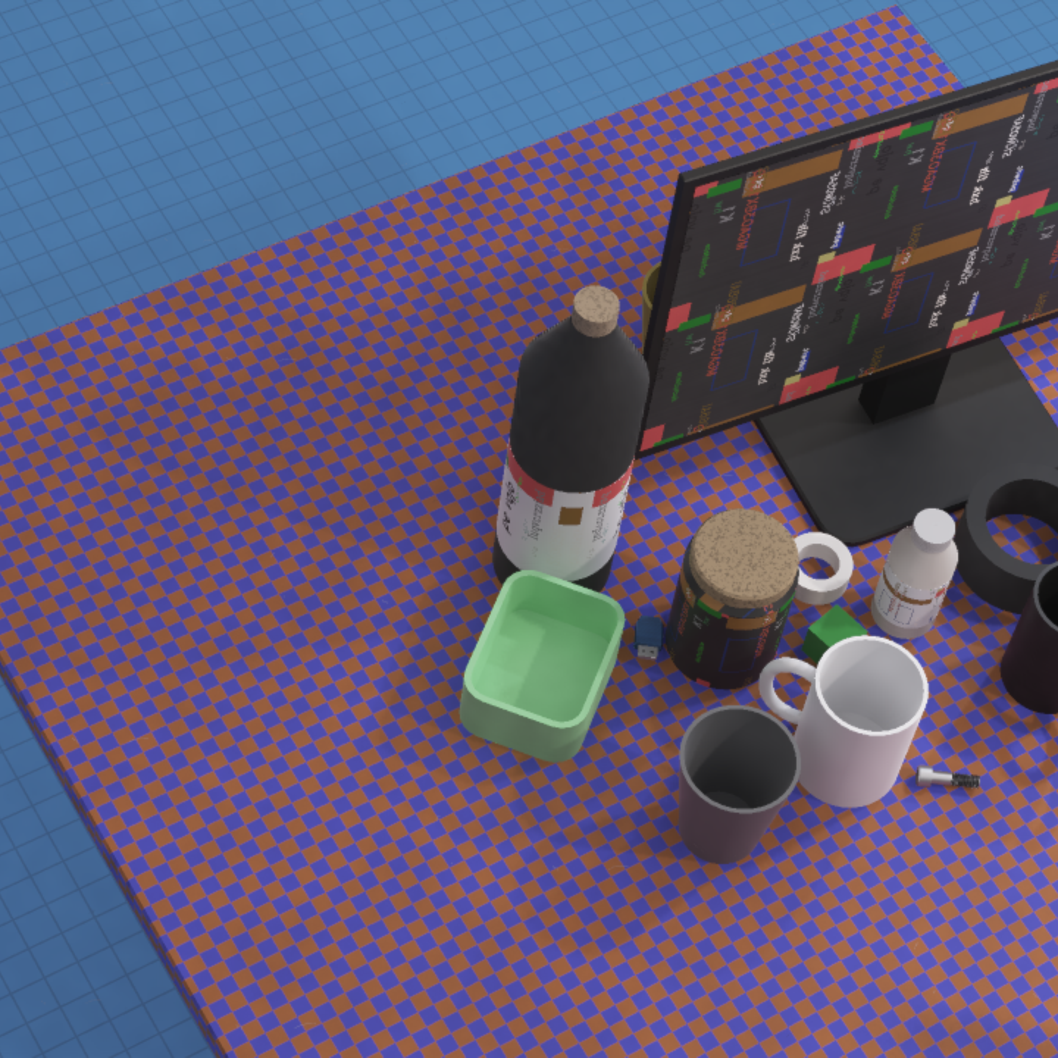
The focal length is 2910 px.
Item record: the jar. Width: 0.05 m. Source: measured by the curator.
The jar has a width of 0.05 m.
